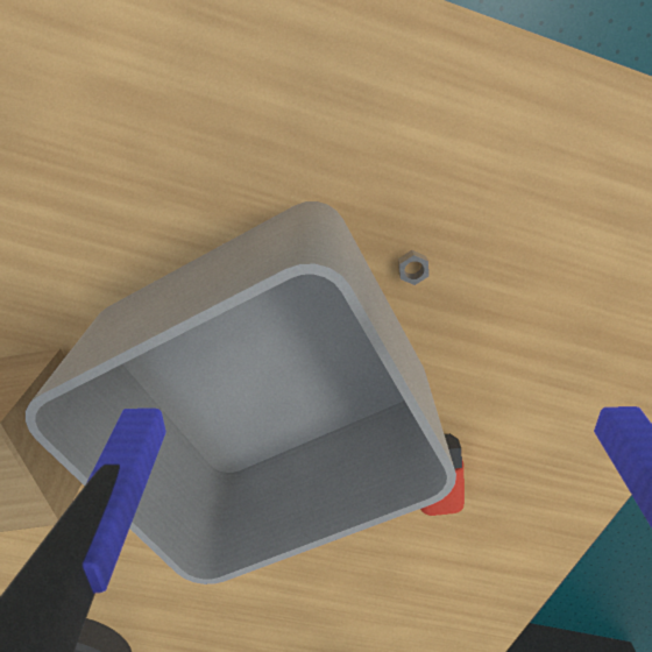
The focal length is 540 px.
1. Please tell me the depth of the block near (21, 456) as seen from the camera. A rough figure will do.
9 inches
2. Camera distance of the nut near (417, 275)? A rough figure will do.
10 inches
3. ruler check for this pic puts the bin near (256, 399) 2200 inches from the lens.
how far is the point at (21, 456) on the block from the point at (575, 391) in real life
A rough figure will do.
11 inches
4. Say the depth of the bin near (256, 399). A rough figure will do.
2200 inches can't be right. It looks like about 11 inches.
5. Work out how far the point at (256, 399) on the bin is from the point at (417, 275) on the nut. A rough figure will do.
4 inches
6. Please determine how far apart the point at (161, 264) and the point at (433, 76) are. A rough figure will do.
6 inches
